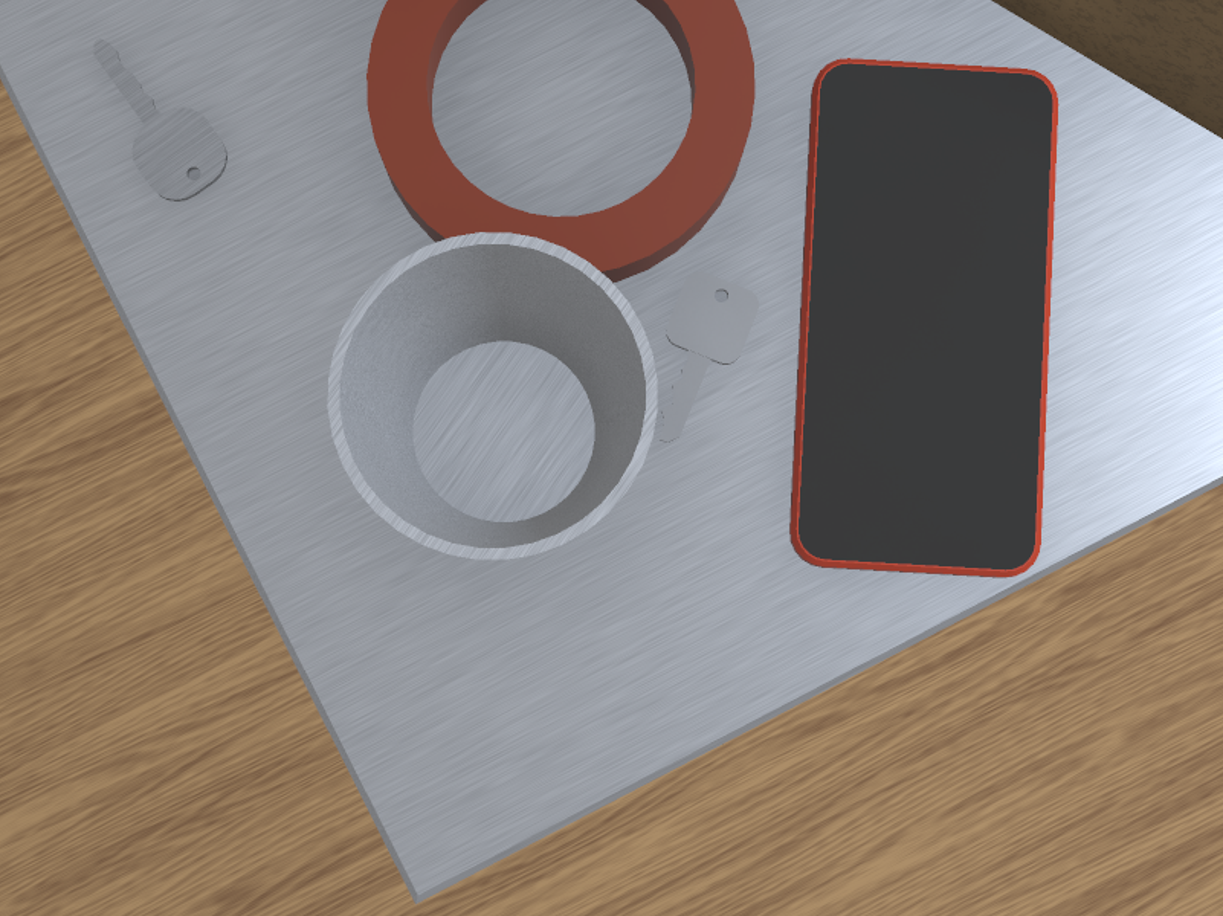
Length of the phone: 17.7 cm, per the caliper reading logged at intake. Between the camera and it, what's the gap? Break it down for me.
Real span = 17.7 cm (from the question)
Opposite edges: (913, 571), (938, 64)
Apparent span = √((938 - 913)² + (571 - 64)²) = 508 px
Focal length ≈ 2460 px
Distance = focal length · real span / apparent span = 2460 · 17.7 / 508 = 85.7 cm
